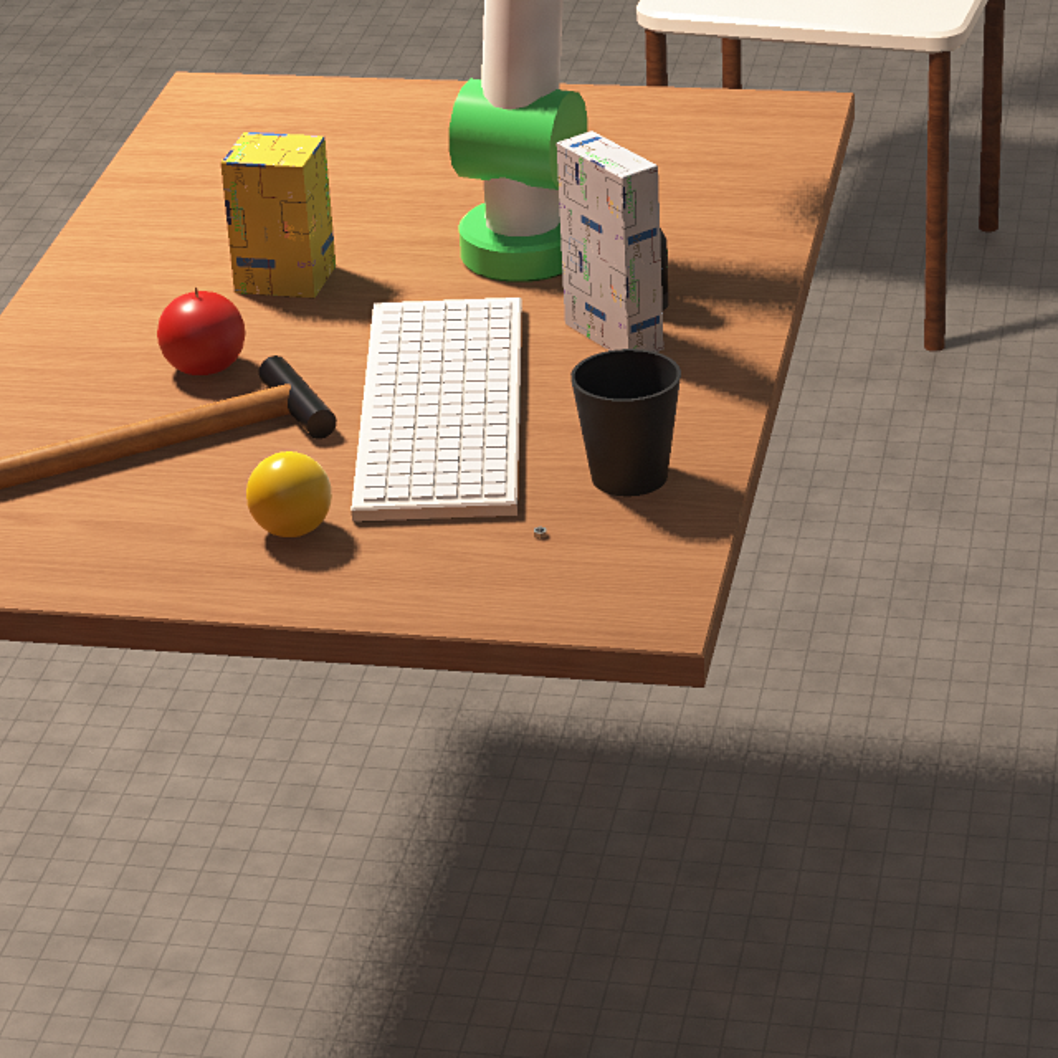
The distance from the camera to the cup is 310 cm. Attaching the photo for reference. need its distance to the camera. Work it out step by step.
Distance from the camera = 310.0 cm (as stated)
There's nothing to calculate: the depth is 310.0 cm.
